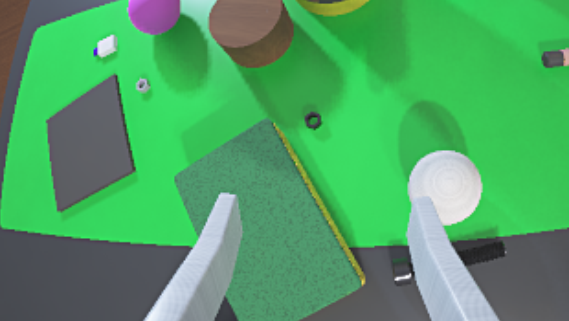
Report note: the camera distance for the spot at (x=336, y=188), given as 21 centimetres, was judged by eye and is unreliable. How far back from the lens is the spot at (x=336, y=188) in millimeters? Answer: That's 232 millimetres.
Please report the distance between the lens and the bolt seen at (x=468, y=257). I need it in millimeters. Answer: It's 192 millimetres away.
